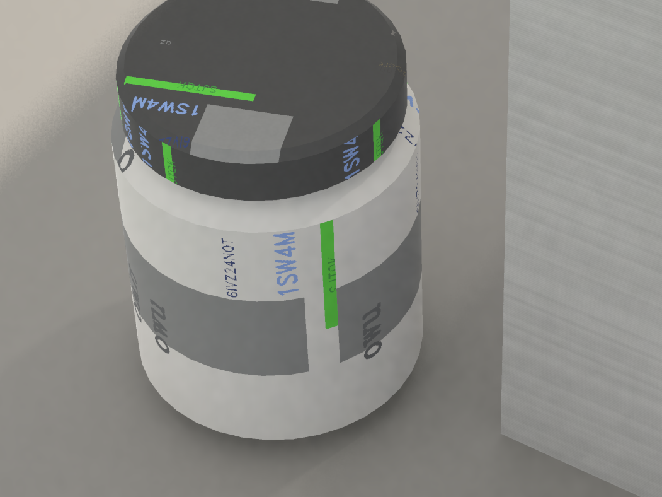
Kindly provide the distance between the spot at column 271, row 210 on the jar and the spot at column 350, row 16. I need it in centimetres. 5.2cm
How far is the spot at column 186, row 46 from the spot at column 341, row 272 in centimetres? 6.2cm
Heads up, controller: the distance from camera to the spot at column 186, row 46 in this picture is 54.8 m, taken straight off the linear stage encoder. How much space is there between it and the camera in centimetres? It looks closer to 54.8cm, so I'd double-check that 54.8 m.
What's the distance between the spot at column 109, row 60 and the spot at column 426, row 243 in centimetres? 11.8cm
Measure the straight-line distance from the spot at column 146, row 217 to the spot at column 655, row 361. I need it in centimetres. 11.9cm
